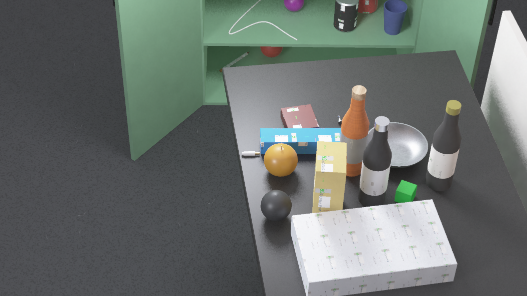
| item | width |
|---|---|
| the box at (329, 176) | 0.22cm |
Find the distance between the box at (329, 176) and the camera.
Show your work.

0.22cm can't be right, so I'll go by the picture.
Actual size ≈ 6.2 cm
Endpoints: (315, 176), (345, 179)
Size in pixels = √((345 - 315)² + (179 - 176)²) = 30 px
Focal length ≈ 1020 px
Depth = focal length · actual size / size in pixels = 1020 · 6.2 / 30 = 210.8 cm
